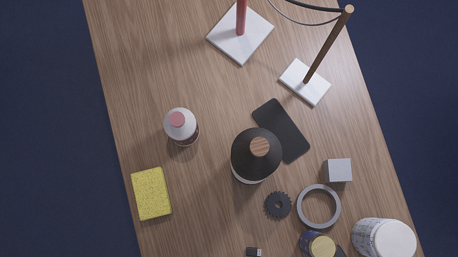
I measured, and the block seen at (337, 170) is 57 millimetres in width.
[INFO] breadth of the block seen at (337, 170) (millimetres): 57
